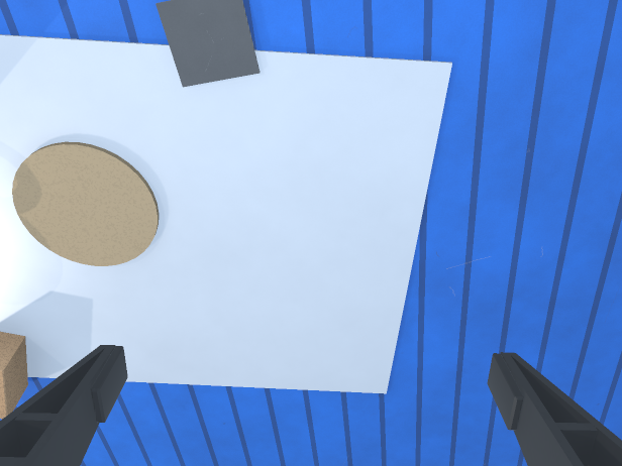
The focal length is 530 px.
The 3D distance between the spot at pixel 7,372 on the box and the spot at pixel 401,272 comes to 0.319 metres.
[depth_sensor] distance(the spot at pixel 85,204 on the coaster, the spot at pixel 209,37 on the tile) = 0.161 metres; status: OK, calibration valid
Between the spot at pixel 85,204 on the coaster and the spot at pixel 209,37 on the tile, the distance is 0.161 metres.
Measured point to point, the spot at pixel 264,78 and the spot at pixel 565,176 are 0.229 metres apart.
